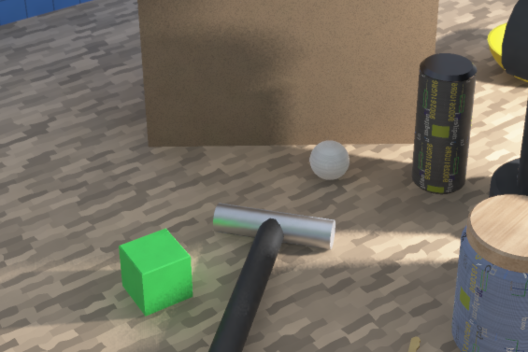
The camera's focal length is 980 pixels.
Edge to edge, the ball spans 3.9 centimetres.
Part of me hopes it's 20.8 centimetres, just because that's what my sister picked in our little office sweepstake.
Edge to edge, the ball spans 3.9 centimetres.
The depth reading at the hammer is 84.4 centimetres.
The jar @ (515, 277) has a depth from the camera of 70.8 centimetres.
